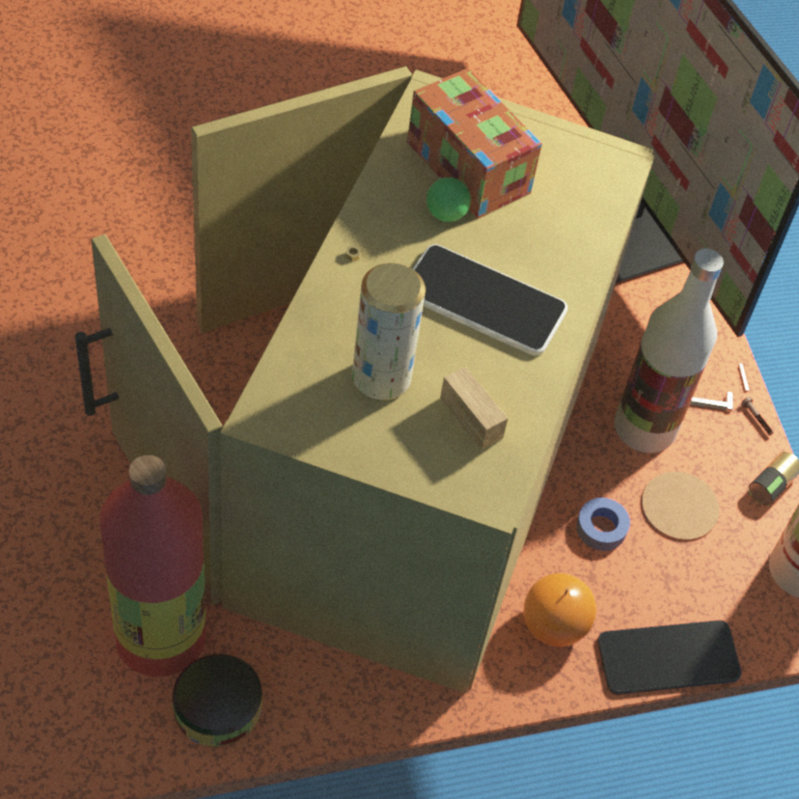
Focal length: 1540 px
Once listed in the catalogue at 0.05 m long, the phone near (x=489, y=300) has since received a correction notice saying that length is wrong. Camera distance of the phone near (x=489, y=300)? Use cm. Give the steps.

Real size ≈ 14.7 cm
Endpoints: (414, 268), (555, 331)
Size in pixels = √((555 − 414)² + (331 − 268)²) = 154 px
Distance from the camera = focal length × real size ÷ size in pixels = 1540 × 14.7 ÷ 154 = 147.0 cm
